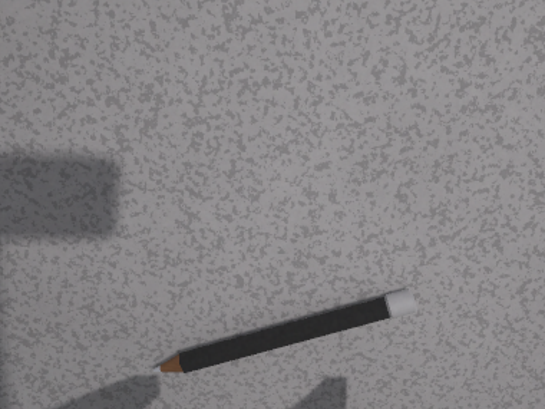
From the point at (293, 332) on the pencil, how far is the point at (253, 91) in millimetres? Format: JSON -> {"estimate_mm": 97}
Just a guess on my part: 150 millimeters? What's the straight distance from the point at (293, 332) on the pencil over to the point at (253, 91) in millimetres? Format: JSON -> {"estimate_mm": 97}
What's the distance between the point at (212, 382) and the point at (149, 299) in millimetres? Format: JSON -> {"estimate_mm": 49}
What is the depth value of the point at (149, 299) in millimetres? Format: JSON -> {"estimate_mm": 212}
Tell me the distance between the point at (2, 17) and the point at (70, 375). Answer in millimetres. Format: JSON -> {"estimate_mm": 147}
